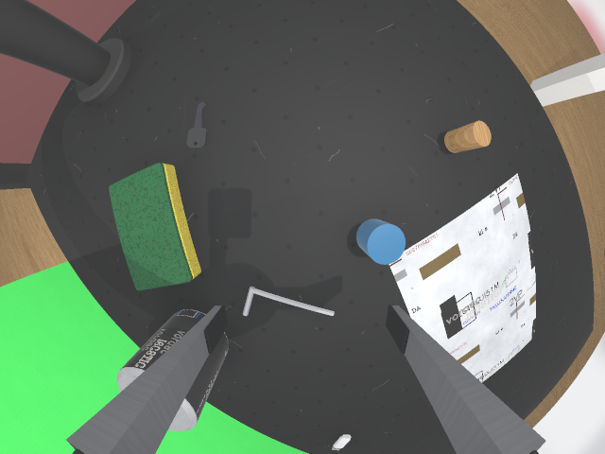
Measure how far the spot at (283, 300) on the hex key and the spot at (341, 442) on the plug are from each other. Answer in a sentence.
I'd say 26.4 cm.

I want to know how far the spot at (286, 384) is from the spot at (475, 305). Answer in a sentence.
It comes to 24.7 cm.

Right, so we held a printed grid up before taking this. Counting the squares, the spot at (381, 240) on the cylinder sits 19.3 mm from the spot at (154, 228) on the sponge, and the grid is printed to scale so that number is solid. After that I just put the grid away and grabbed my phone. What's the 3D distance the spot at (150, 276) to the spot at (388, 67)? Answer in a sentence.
I get 30.8 cm.

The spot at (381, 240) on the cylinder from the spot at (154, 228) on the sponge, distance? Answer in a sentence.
About 19.3 cm, going by the photo. Is 19.3 mm a typo?

